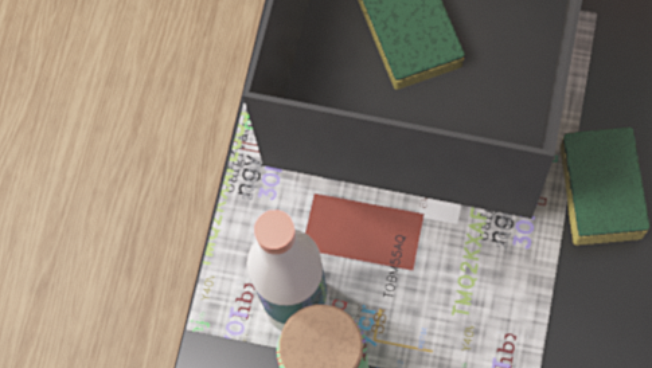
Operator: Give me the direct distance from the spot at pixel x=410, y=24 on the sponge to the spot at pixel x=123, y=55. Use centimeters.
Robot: 109.1 cm.
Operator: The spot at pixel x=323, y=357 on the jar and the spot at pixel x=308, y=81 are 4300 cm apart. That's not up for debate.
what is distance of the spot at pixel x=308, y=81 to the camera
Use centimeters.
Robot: 121.6 cm.
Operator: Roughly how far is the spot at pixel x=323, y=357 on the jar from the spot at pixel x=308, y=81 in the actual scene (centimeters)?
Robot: It looks closer to 31.8 cm, so I'd double-check that 4300 cm.
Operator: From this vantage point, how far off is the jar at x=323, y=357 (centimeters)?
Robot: 100.9 cm.
